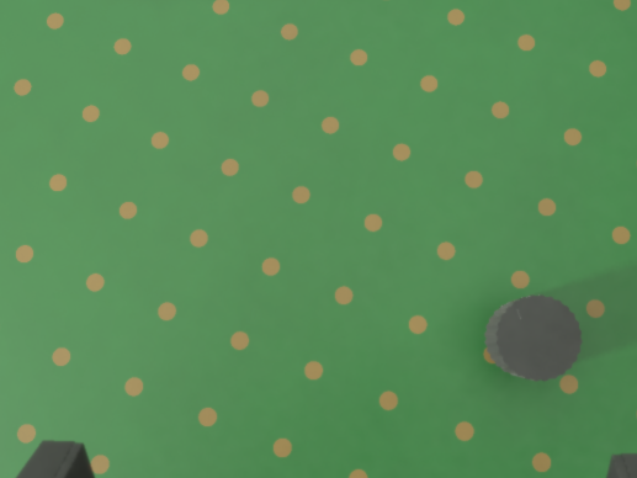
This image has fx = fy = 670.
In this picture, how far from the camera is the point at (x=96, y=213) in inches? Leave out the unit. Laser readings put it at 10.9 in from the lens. 10.9
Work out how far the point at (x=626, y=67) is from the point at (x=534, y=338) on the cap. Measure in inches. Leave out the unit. 4.8
